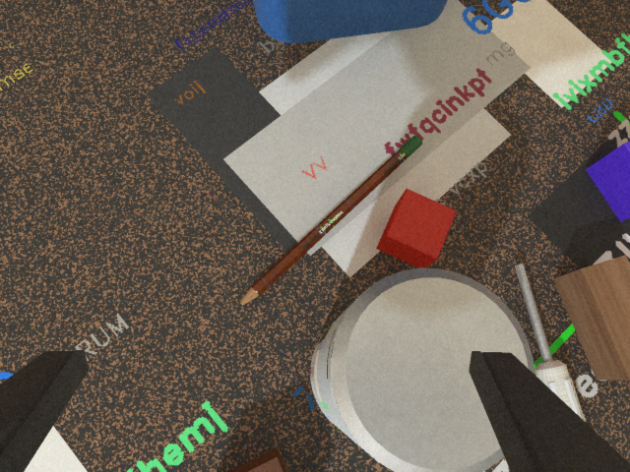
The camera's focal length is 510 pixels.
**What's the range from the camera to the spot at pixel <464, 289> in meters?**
Around 0.167 meters

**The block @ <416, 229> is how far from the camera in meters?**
Around 0.27 meters

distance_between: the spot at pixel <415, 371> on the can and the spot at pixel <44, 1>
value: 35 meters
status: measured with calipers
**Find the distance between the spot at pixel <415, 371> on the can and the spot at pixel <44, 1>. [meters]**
It looks closer to 0.323 meters, so I'd double-check that 35 meters.

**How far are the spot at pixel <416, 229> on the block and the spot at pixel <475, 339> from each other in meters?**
Around 0.113 meters

